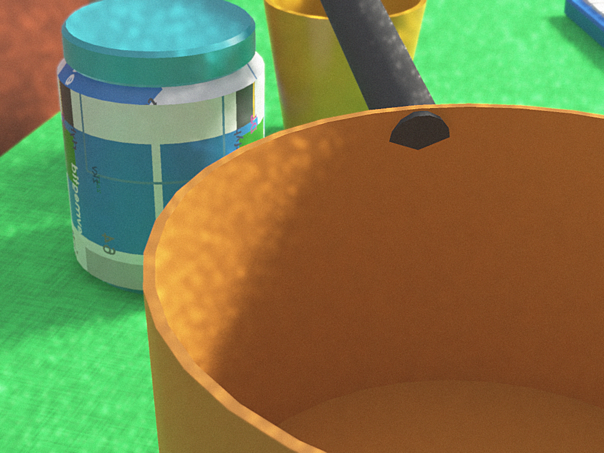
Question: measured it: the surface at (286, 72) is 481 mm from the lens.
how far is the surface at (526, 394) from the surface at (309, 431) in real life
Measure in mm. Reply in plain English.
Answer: Taking depth into account, the surface at (309, 431) and the surface at (526, 394) are 71 mm apart.

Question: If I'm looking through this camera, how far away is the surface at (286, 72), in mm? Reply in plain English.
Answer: The z-distance from the camera to the surface at (286, 72) is 481 mm.

